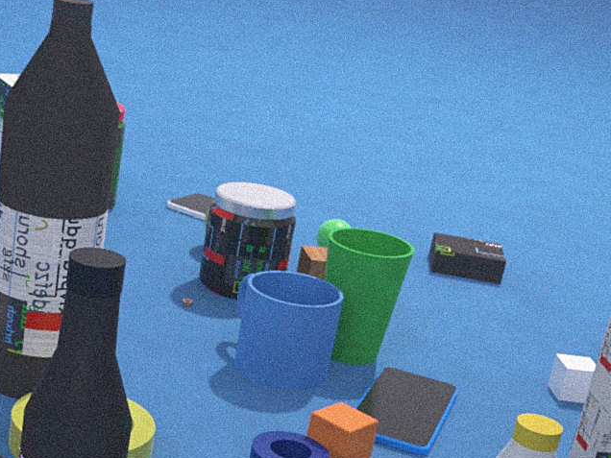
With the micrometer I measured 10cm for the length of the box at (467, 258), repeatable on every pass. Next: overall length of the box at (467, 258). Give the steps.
Physical size ≈ 10.0 cm (your figure)
So the length is 10.0 cm.
